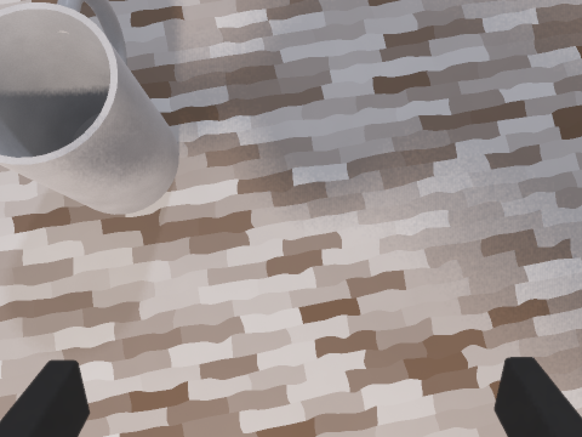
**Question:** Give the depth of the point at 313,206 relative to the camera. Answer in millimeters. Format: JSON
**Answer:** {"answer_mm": 292}

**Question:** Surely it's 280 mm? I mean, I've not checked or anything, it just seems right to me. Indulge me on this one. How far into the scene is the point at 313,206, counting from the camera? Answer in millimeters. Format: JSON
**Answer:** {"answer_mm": 292}

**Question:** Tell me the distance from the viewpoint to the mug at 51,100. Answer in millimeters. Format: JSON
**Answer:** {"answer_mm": 261}

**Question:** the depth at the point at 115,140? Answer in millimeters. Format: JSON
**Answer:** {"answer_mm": 207}

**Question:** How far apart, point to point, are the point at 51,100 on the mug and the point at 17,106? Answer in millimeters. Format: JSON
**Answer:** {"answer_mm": 24}

